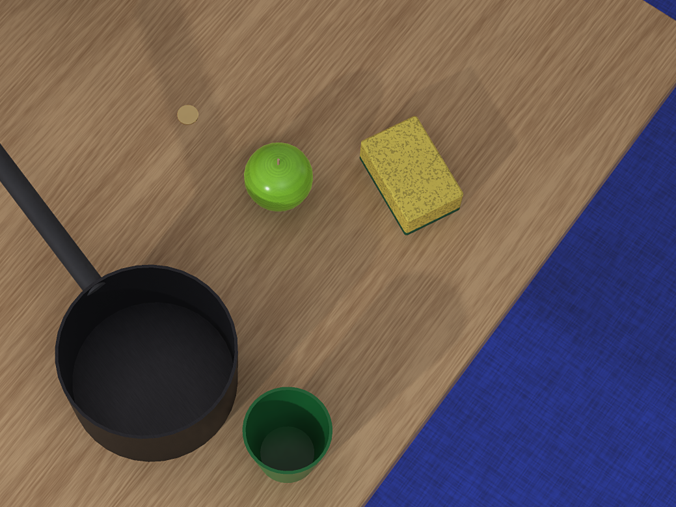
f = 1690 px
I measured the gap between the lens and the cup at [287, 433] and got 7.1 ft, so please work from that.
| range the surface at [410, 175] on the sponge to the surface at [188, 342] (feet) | 1.2 |
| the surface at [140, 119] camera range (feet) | 7.6 |
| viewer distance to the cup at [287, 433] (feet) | 7.1 |
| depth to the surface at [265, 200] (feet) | 7.3 |
